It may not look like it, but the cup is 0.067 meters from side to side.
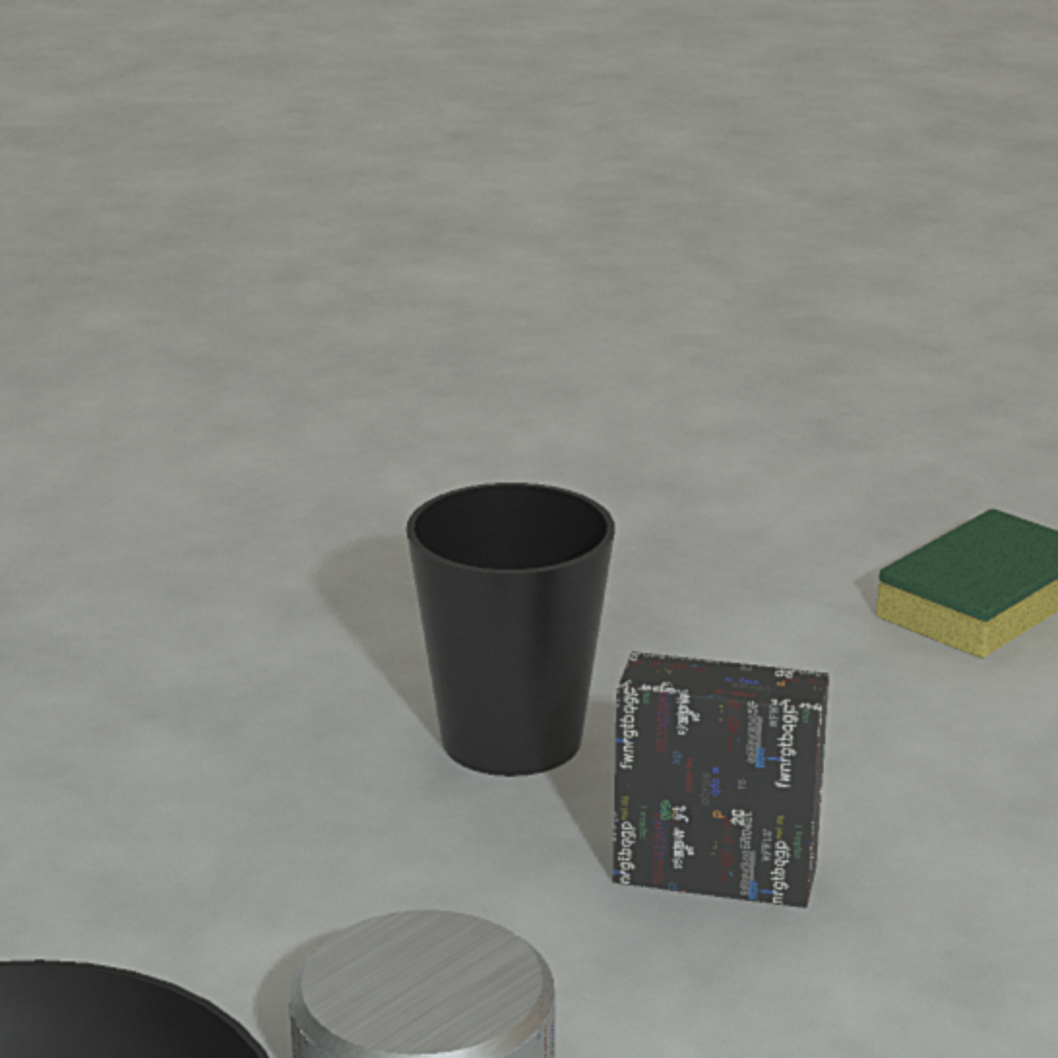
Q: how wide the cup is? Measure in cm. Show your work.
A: Real span ≈ 6.7 cm (as stated)
There's nothing to calculate: the width is 6.7 cm.
